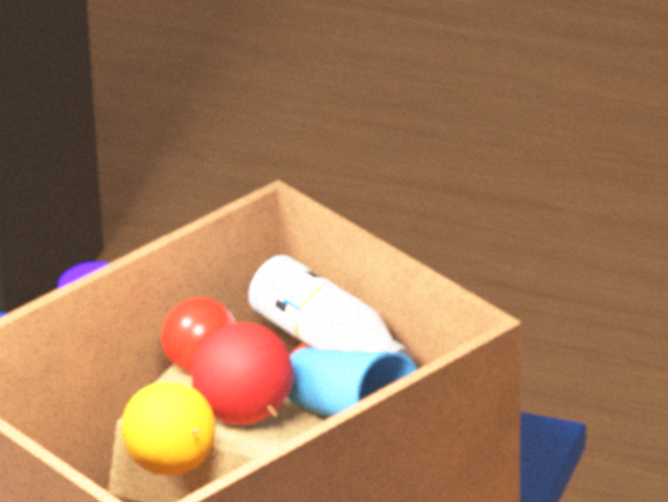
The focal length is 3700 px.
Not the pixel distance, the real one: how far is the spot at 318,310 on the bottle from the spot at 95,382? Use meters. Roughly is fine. 0.2 metres.
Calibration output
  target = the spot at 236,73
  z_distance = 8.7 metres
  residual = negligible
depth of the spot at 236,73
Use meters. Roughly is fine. 8.7 metres.
